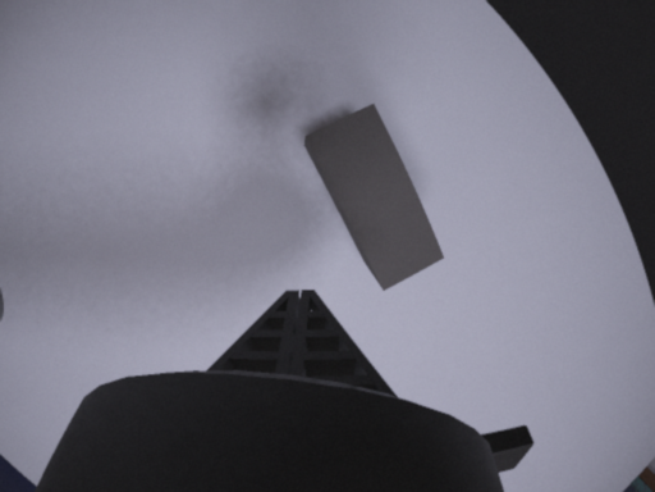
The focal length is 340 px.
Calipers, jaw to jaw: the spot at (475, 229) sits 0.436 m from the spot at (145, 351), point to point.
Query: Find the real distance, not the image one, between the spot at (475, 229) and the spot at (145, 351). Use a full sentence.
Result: A straight line from the spot at (475, 229) to the spot at (145, 351) would be 0.436 m long.
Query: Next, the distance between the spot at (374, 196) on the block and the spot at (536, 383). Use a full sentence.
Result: Taking depth into account, the spot at (374, 196) on the block and the spot at (536, 383) are 0.435 m apart.
